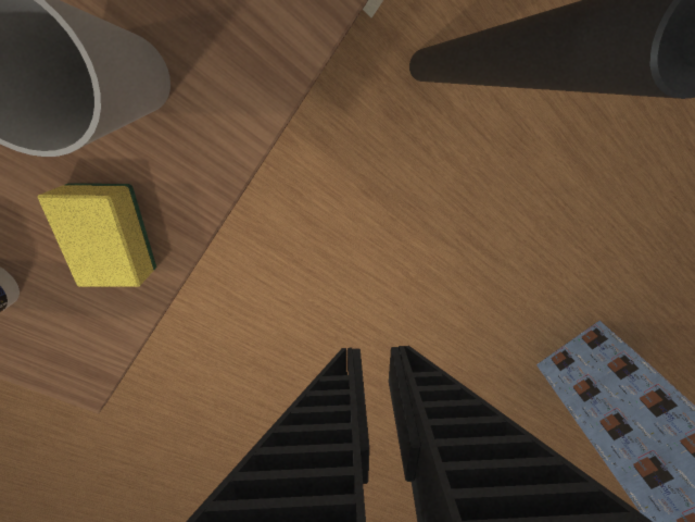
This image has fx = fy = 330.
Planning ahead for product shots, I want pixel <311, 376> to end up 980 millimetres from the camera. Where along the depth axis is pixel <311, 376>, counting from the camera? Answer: 1699 millimetres
